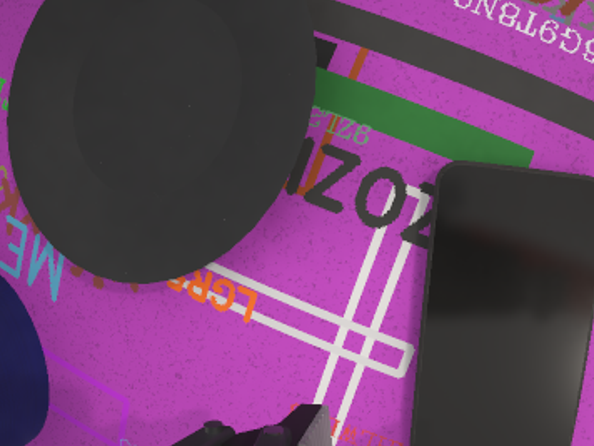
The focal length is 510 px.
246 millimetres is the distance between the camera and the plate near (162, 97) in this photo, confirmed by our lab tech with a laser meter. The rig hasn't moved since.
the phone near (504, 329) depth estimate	205 millimetres.
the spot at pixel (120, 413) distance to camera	270 millimetres.
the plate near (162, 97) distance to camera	246 millimetres.
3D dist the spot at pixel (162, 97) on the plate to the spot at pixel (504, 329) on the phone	194 millimetres.
